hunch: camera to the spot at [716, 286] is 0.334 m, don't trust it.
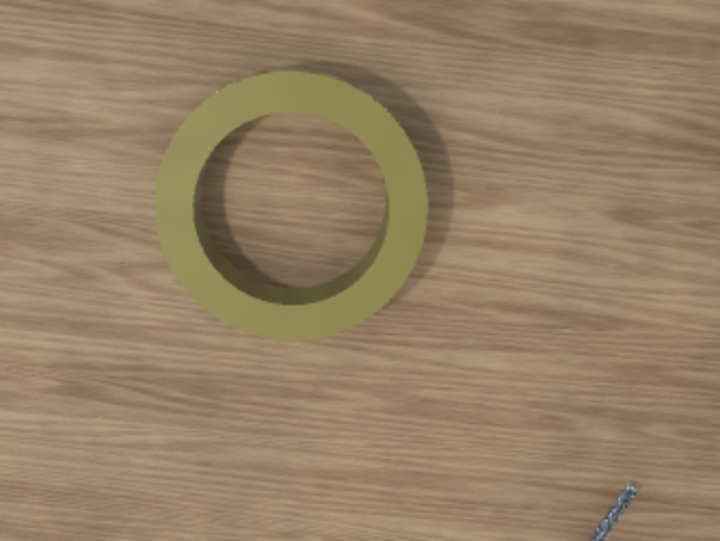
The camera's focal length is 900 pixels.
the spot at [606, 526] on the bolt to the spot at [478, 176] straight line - 0.171 m.
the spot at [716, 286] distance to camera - 0.389 m.
